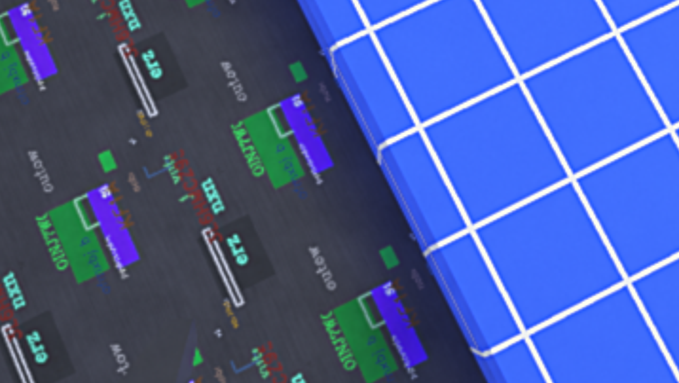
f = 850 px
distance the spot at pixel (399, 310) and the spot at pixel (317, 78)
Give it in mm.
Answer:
Around 253 millimeters, point to point.
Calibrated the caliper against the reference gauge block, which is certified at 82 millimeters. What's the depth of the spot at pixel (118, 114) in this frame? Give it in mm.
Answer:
Roughly 900 millimeters.
